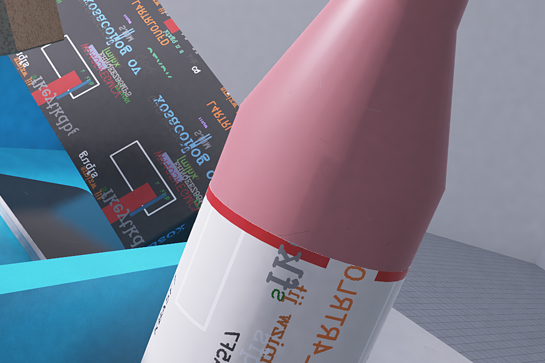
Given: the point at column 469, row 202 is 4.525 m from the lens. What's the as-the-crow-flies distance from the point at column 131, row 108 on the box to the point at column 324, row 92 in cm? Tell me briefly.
24.8 cm
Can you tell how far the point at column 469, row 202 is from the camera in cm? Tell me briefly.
The depth is 452.5 cm.
